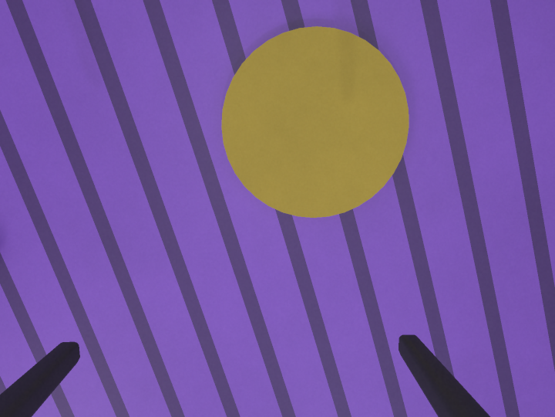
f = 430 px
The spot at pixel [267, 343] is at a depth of 23 centimeters.
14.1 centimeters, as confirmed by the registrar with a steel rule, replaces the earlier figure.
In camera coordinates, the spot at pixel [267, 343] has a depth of 14.1 centimeters.
